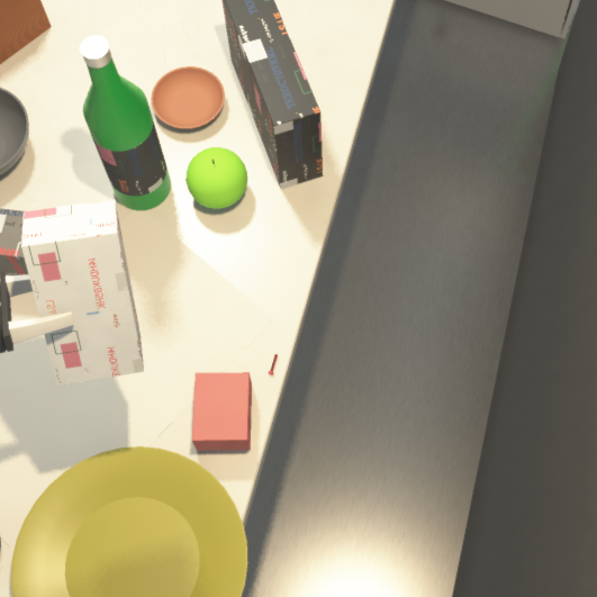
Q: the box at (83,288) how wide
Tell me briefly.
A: 8.6cm or so.
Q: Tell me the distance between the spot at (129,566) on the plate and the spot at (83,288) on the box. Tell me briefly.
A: 38.2cm
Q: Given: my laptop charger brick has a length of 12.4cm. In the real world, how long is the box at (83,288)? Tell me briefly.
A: 17.6cm, roughly.
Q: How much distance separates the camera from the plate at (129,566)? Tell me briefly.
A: Roughly 119.5cm from the viewpoint.
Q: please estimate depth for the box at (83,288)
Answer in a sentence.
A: It's 98.3cm away.
